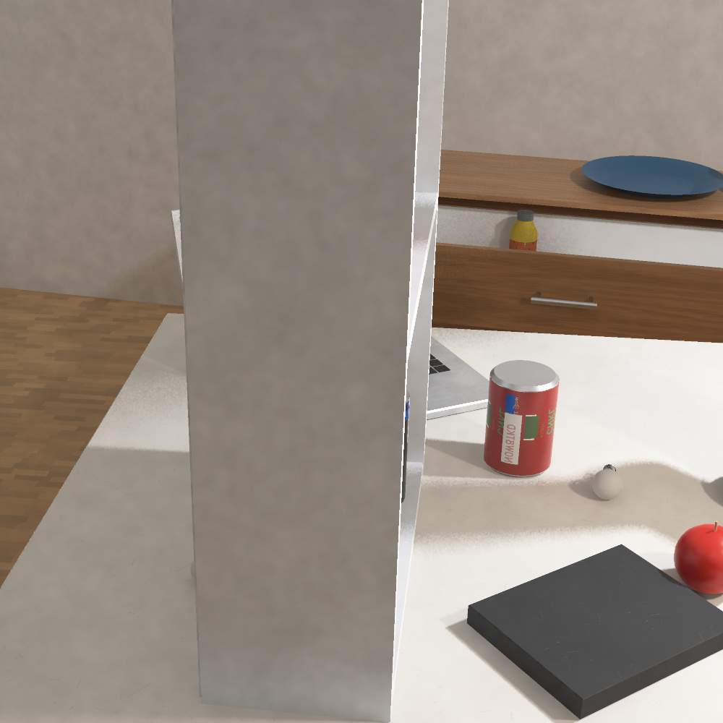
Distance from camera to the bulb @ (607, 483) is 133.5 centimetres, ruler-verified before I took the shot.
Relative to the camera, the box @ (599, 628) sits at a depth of 110.1 centimetres.
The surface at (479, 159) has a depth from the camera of 257.1 centimetres.
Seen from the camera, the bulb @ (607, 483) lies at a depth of 133.5 centimetres.
